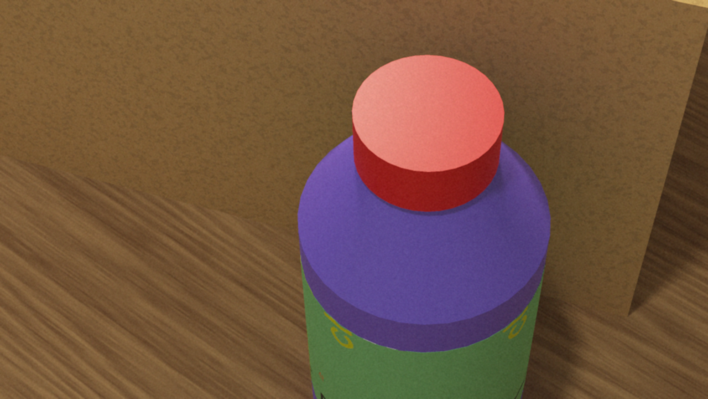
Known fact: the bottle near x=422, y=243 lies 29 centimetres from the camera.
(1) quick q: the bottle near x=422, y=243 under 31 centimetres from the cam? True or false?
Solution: True
